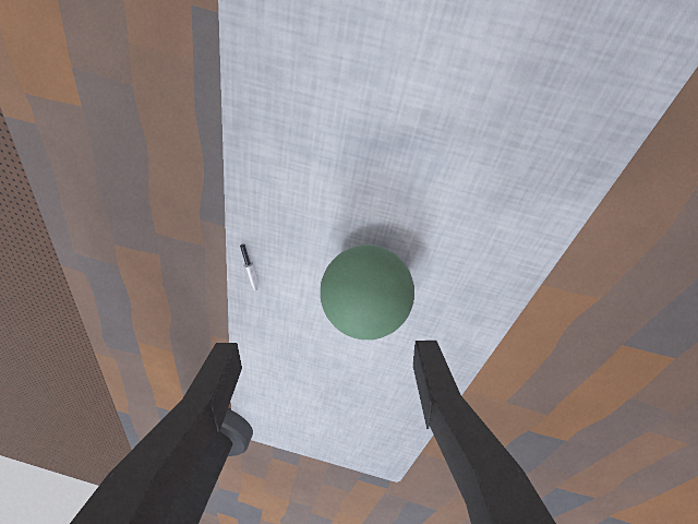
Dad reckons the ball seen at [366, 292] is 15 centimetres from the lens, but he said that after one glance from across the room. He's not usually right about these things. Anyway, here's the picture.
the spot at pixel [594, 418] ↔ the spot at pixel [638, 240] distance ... 19 centimetres
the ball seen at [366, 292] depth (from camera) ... 20 centimetres
